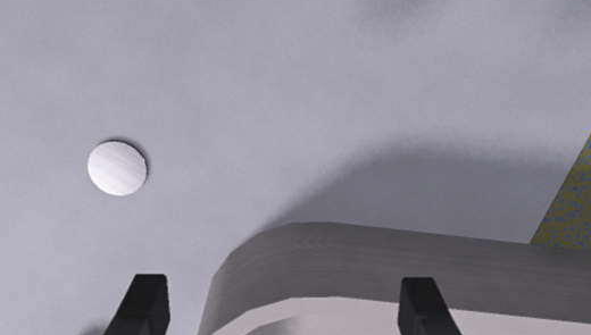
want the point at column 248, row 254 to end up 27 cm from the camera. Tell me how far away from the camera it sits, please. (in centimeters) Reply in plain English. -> It's about 20.3 cm away.
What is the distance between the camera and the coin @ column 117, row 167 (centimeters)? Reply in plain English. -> Depth: 19.9 cm.
